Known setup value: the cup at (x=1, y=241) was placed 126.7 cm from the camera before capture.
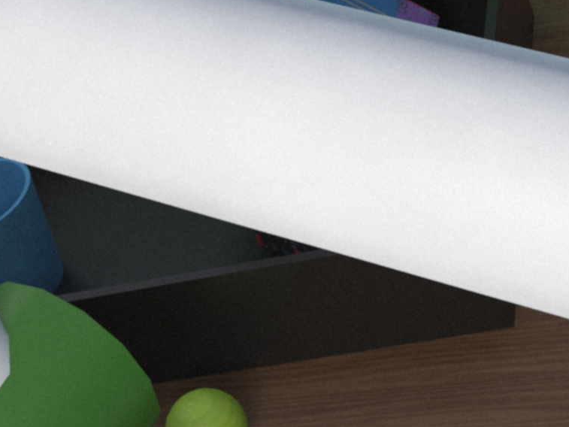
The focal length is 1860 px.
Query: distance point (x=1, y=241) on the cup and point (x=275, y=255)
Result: 18.5 cm.
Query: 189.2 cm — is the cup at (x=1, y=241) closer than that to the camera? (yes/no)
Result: Yes.
